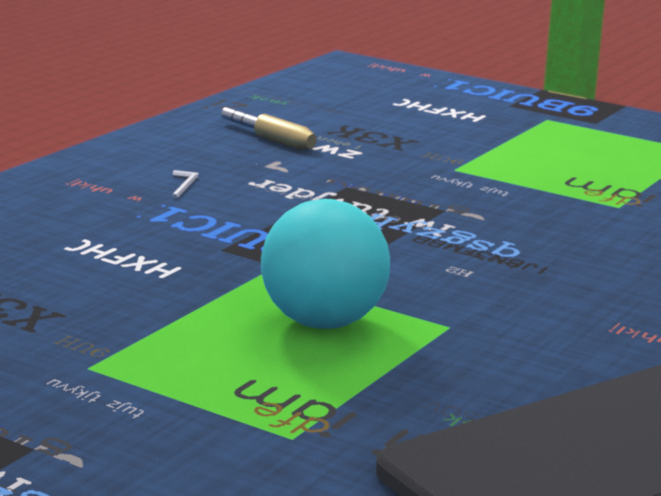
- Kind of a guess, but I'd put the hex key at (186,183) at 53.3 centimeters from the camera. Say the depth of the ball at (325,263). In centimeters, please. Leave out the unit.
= 56.5
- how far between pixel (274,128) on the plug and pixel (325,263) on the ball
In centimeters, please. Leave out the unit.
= 24.9
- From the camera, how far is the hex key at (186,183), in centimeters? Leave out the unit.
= 73.7
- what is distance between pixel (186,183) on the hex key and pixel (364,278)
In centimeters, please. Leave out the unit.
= 19
